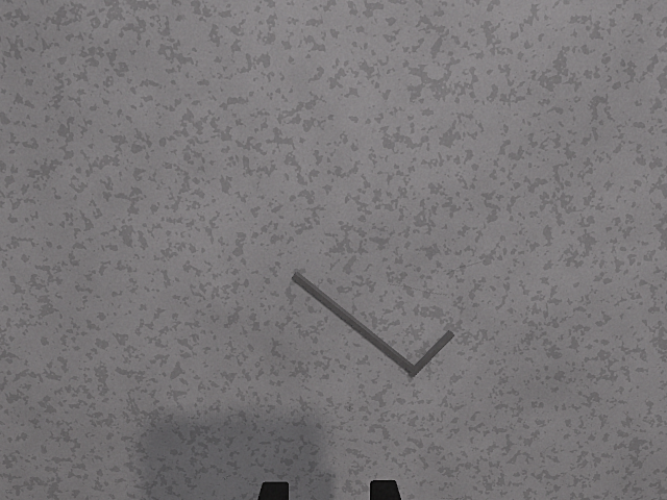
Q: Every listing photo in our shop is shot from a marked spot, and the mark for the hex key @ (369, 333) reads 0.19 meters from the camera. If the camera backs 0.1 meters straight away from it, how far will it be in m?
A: That would be 0.29 meters.
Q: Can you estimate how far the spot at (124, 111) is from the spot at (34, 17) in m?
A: Straight line: 0.03 meters.
